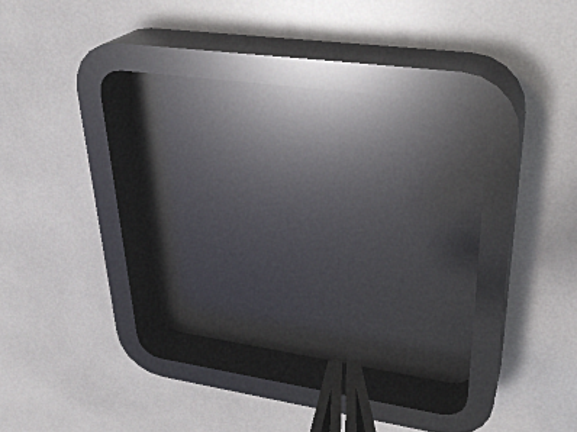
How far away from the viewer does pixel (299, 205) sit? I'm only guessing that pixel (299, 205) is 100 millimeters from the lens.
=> 201 millimeters
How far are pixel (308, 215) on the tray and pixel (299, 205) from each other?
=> 4 millimeters
